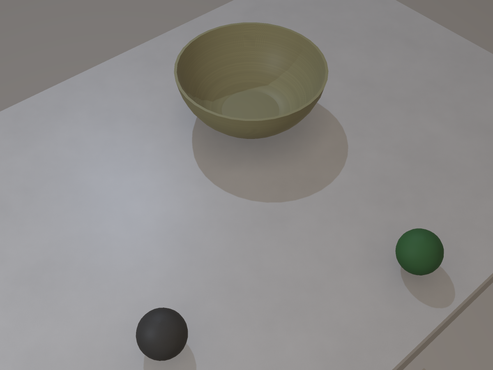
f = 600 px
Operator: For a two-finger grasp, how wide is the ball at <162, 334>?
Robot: Looks like 4.2 cm.
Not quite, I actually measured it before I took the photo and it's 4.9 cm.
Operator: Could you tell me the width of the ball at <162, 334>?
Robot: The answer is 4.9 cm.
